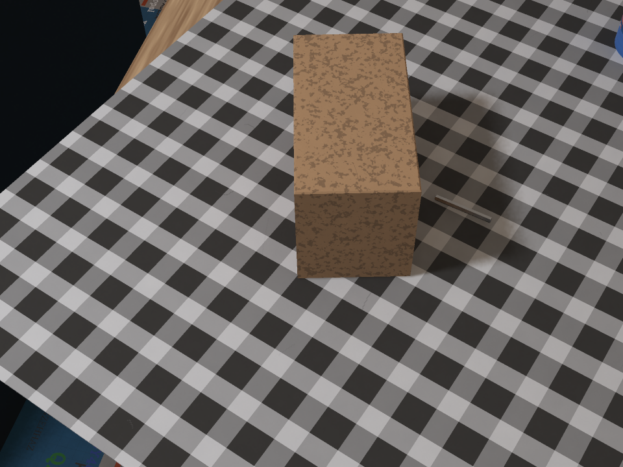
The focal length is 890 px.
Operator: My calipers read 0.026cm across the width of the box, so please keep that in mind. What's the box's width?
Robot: It looks closer to 6cm, so I'd double-check that 0.026cm.
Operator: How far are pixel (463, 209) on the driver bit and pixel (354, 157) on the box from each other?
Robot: Estimated: 10cm.
